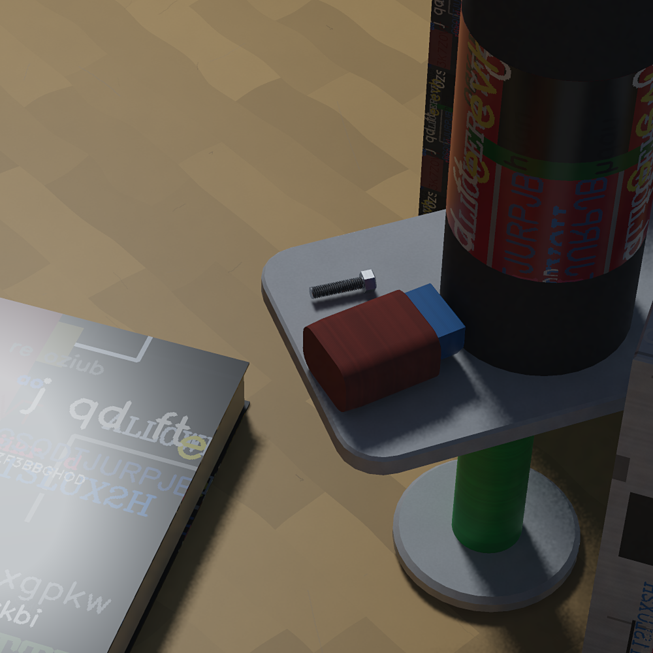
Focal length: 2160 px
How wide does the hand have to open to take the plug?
About 2.8 cm across.
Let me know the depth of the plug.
That's 63.2 cm.
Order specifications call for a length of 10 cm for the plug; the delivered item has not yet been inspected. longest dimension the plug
Approximately 4.6 cm.
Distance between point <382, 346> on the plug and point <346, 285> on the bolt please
They're about 4.3 cm apart.
